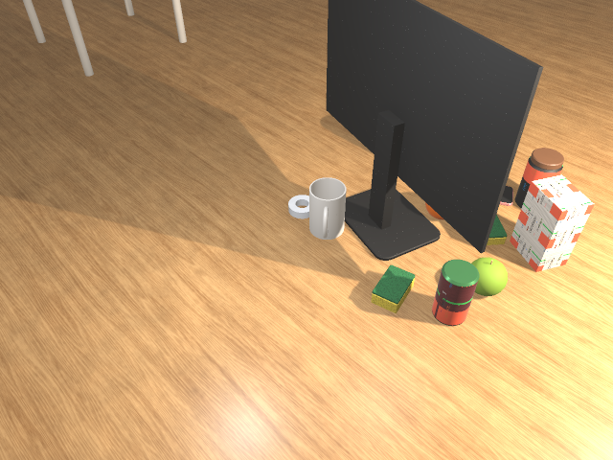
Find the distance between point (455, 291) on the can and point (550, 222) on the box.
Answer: Close to 26.2 cm.
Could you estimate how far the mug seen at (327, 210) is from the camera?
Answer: About 109.1 cm.
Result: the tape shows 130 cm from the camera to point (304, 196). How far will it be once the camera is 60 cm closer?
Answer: That comes to 70 cm.
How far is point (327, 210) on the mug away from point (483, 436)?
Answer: It comes to 53.4 cm.
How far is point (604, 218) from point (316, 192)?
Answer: It comes to 70.5 cm.
